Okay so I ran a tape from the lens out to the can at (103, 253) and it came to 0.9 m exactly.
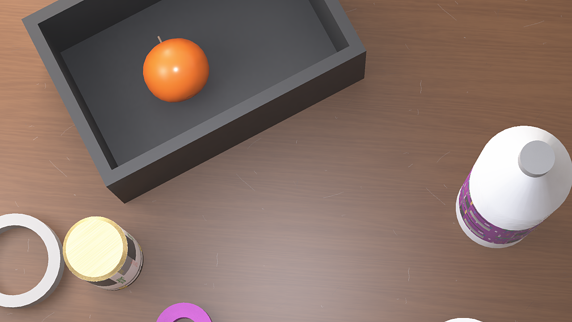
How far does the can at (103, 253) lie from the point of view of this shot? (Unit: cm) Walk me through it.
Distance ≈ 90.0 cm (from the question)
Answer: 90.0 cm
